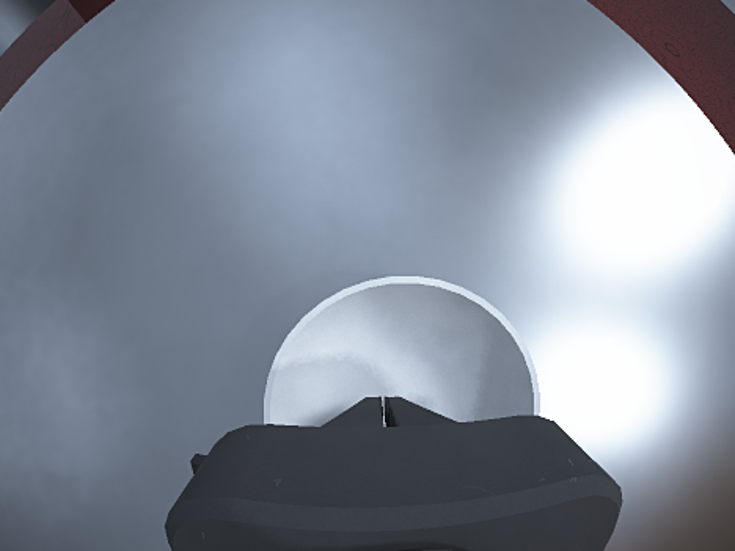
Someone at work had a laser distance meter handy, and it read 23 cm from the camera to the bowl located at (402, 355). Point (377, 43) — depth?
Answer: 28.8 cm
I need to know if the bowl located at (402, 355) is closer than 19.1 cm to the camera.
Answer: no
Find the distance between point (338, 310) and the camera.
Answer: 20.8 cm
